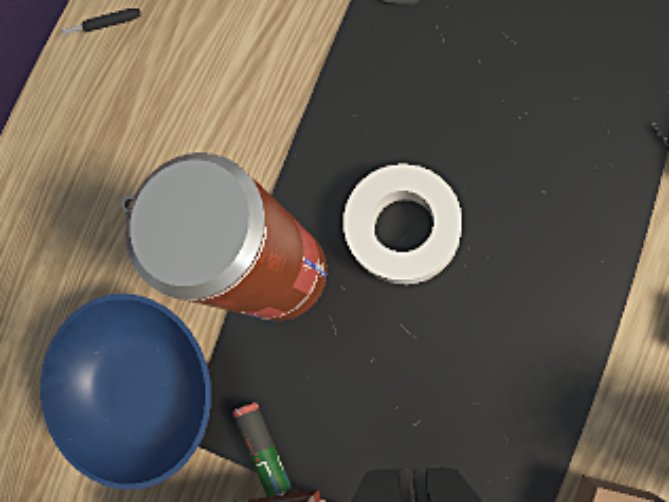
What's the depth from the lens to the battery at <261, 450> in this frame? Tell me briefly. Roughly 32.2 centimeters.
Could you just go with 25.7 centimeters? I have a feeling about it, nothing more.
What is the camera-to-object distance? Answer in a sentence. It's about 32.2 centimeters away.
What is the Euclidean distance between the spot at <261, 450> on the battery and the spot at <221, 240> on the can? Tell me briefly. Roughly 15 centimeters in a straight line.
